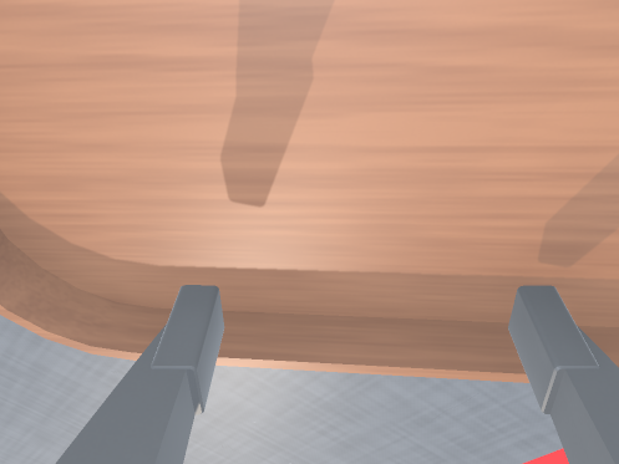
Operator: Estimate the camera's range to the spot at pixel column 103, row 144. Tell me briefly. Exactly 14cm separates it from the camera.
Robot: From what you told me, 14cm.
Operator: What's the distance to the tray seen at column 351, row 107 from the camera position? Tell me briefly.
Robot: Depth: 12cm.
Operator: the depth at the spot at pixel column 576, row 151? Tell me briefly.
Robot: 12cm from the camera.
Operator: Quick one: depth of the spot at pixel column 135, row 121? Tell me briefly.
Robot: Depth: 13cm.
